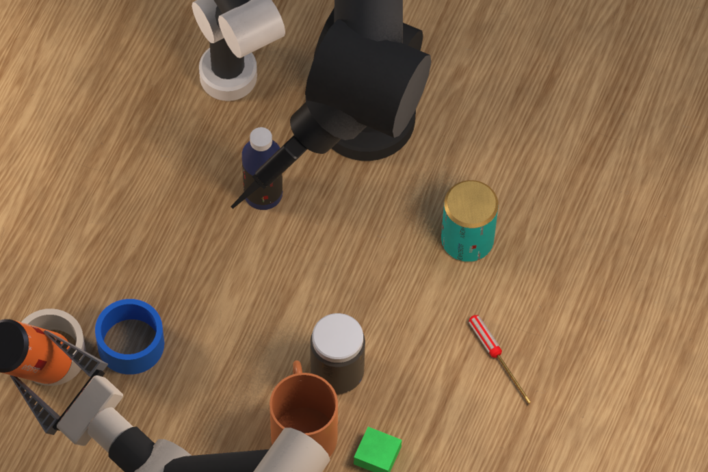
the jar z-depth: 3.45 m.
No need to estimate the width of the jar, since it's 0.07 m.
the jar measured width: 0.07 m.
